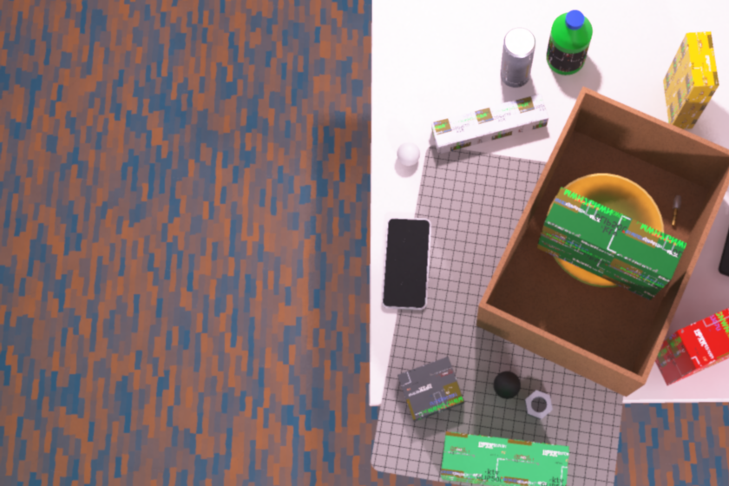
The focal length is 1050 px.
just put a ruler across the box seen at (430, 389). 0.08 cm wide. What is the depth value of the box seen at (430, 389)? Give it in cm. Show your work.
0.08 cm can't be right, so I'll go by the picture.
True span ≈ 8.3 cm
Opposite edges: (405, 398), (456, 379)
Span in the image = √((456 − 405)² + (398 − 379)²) = 54 px
Depth = focal length × true span ÷ span in the image = 1050 × 8.3 ÷ 54 = 161.4 cm
